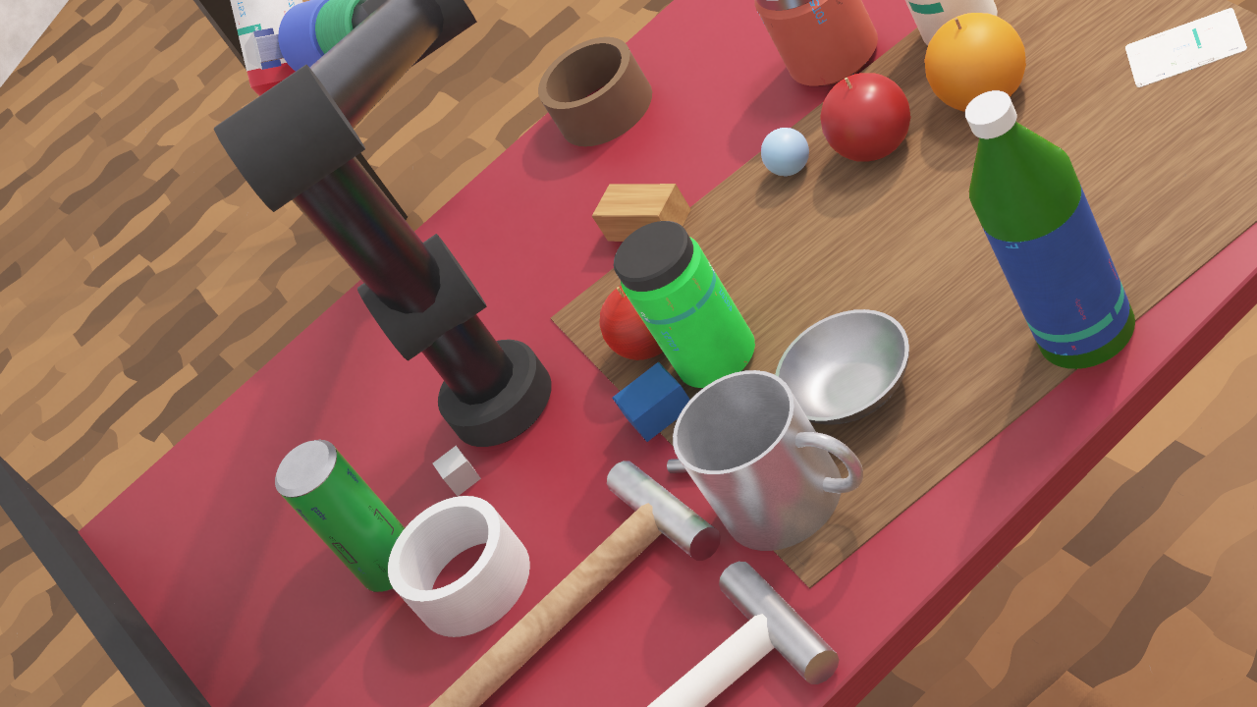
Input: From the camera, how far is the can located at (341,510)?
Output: about 151 centimeters
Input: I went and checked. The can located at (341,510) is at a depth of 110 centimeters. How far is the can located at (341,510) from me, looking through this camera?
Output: 110 centimeters
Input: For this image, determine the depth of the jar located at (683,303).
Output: about 109 centimeters
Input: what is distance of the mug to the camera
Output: about 101 centimeters
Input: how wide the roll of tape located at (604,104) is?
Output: about 7 centimeters
